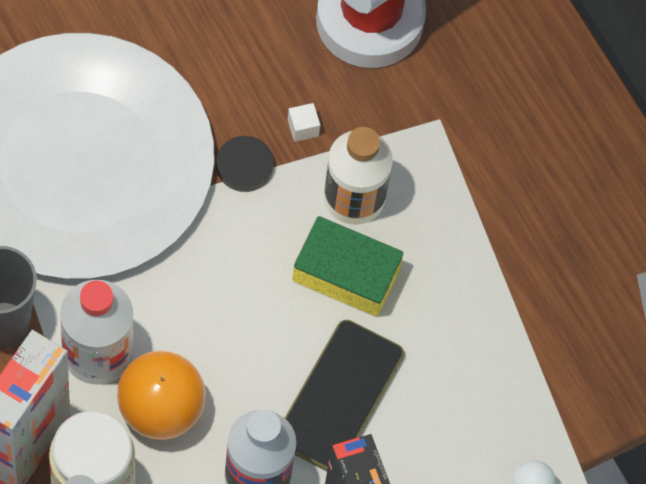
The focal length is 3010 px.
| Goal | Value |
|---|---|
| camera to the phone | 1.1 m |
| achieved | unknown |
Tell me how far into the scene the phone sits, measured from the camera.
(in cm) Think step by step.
Physical span: about 14.3 cm
Endpoints: (303, 459), (375, 333)
Span in pixels = sqrt((375 - 303)^2 + (459 - 333)^2) = 145 px
Depth = focal length * physical span / span in pixels = 3010 * 14.3 / 145 = 296.8 cm
